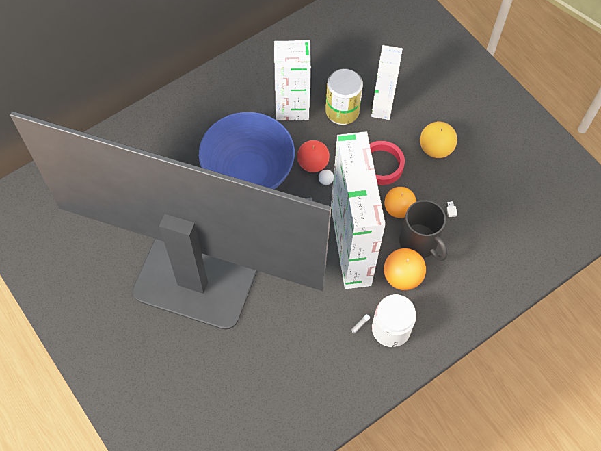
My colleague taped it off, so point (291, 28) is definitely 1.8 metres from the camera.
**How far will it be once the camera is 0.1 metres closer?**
1.7 metres.

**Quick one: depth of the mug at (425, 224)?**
Approx. 1.59 metres.

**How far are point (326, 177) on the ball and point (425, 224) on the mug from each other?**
Approx. 0.2 metres.

